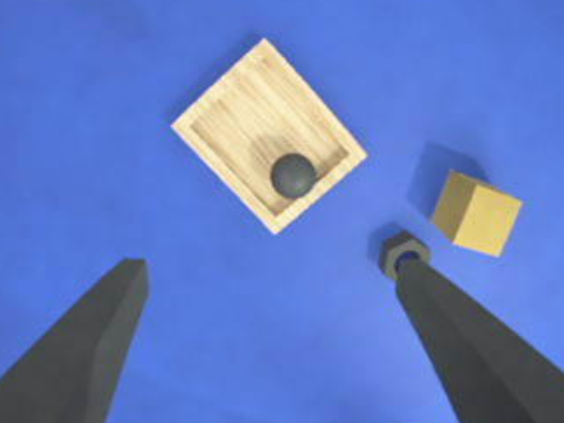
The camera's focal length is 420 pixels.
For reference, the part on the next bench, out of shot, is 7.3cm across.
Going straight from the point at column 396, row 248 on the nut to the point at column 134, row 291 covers 20.1cm.
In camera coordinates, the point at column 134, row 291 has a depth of 11cm.
